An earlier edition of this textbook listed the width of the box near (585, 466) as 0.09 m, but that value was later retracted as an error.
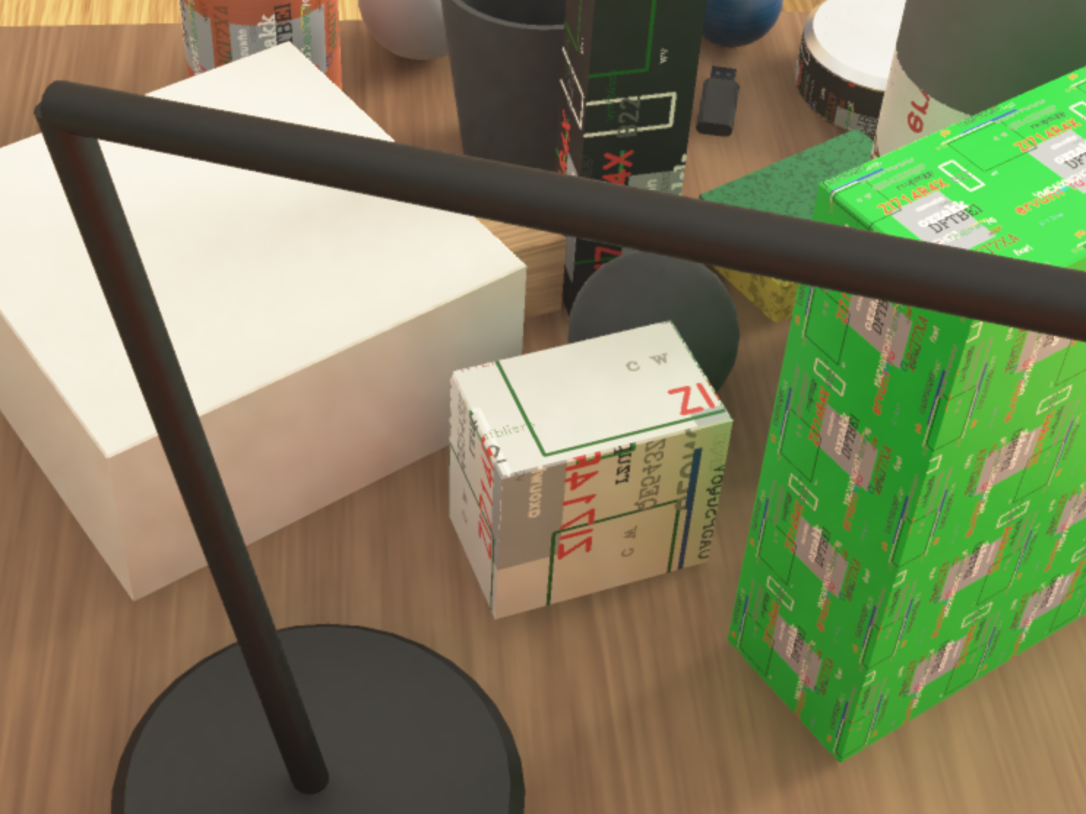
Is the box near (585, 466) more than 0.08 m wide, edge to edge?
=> Yes.
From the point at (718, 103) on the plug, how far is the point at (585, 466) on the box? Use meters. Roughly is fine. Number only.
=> 0.31
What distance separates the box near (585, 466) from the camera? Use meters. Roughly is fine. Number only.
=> 0.6
